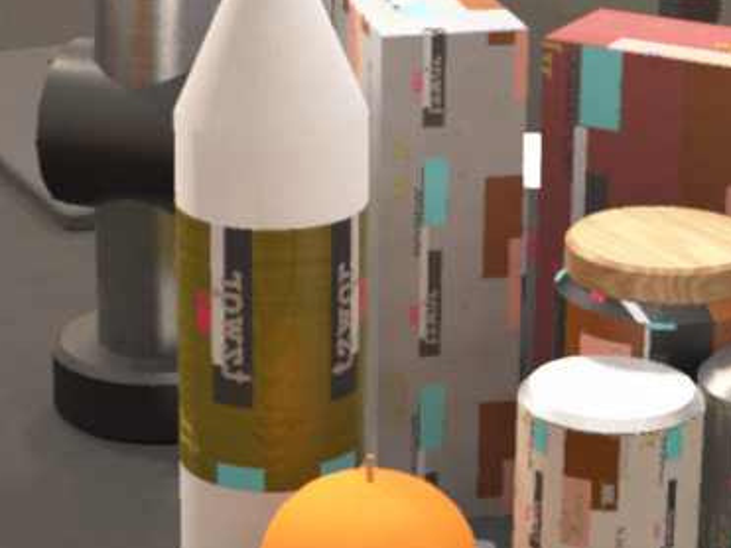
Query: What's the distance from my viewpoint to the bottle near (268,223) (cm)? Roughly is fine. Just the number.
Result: 102
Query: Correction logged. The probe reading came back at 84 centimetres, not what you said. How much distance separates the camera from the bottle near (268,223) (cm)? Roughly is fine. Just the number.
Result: 84
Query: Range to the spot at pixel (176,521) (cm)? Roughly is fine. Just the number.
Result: 93
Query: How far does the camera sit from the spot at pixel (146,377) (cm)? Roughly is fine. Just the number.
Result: 98
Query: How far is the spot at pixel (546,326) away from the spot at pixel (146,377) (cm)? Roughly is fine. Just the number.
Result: 15
